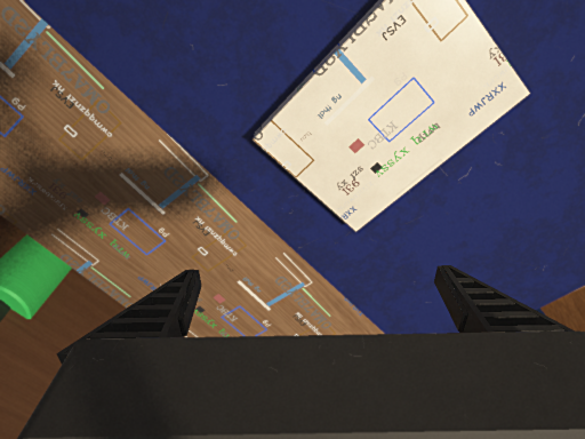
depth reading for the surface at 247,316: 52 cm.
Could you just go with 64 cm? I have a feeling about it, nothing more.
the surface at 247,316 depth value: 52 cm.
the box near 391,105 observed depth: 35 cm.
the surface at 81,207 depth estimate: 43 cm.
